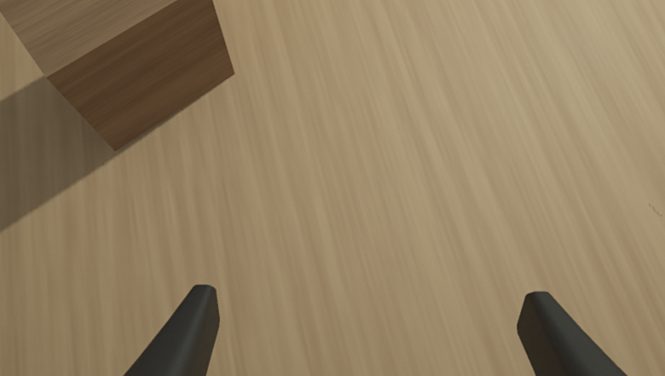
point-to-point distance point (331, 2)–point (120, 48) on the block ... 9.4 cm
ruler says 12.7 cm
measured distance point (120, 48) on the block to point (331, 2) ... 12.7 cm
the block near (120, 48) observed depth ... 20 cm
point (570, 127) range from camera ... 25.6 cm
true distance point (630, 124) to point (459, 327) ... 13.8 cm
